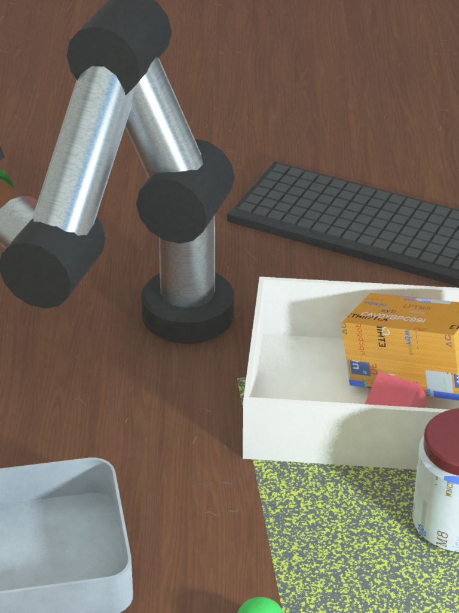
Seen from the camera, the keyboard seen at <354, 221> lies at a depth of 6.1 feet.
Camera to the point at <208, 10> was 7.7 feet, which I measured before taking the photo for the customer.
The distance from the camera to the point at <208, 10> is 7.7 feet.
